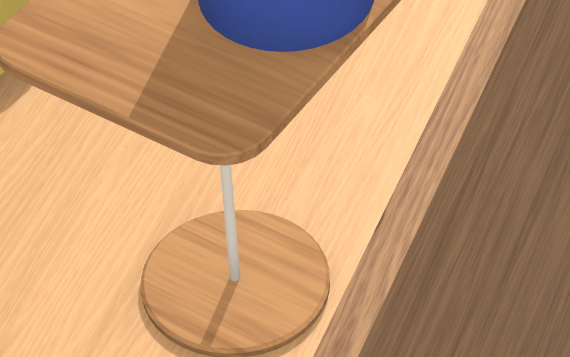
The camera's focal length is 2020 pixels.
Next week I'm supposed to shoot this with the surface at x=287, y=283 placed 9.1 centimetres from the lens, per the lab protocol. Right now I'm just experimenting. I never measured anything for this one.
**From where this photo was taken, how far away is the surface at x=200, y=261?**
115.9 centimetres

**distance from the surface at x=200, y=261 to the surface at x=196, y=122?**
23.3 centimetres

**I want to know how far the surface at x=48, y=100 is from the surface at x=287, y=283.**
22.2 centimetres

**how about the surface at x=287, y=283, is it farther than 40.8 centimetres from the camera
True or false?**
true

